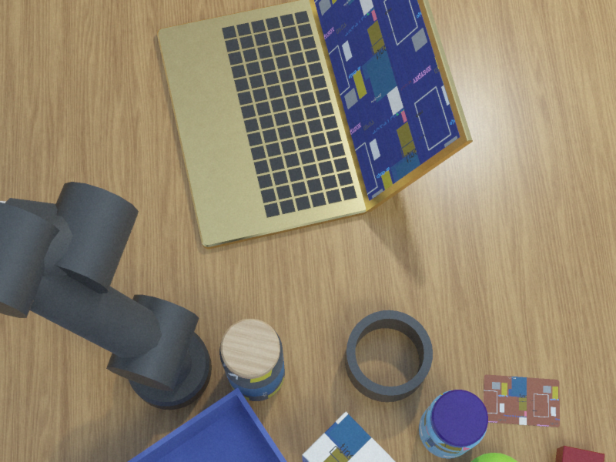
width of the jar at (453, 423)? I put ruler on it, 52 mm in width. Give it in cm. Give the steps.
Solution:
True size = 5.2 cm (from the question)
So the width is 5.2 cm.
